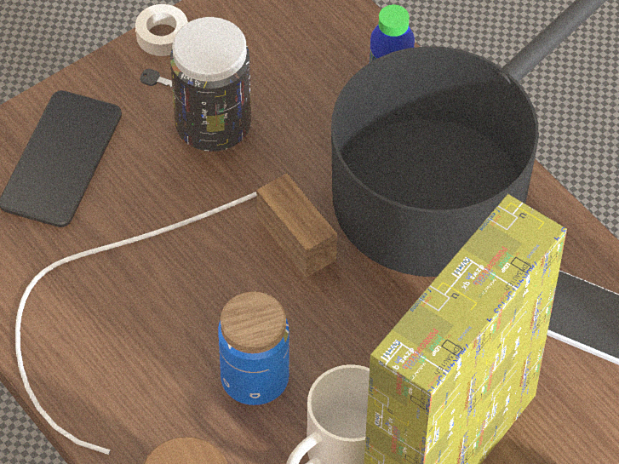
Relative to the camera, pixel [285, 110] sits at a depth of 2.22 m.
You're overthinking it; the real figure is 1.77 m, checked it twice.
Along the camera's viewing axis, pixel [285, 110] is 1.77 m out.
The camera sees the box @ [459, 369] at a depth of 1.39 m.
